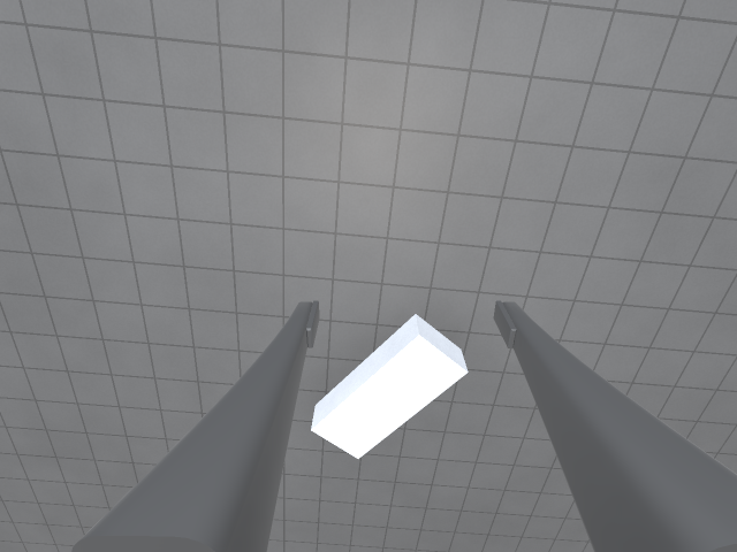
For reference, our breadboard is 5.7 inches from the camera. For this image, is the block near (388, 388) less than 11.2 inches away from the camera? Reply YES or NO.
YES

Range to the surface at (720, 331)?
7.2 inches

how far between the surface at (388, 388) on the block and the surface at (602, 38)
5.9 inches

